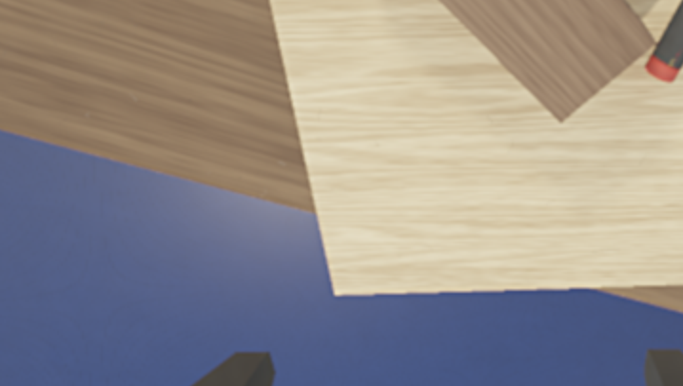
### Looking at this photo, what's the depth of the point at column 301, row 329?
Roughly 64.8 inches from the viewpoint.

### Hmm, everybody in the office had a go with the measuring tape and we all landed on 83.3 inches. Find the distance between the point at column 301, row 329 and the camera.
83.3 inches.

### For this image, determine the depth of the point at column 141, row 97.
Depth: 18.5 inches.

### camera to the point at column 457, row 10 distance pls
The depth is 13.8 inches.

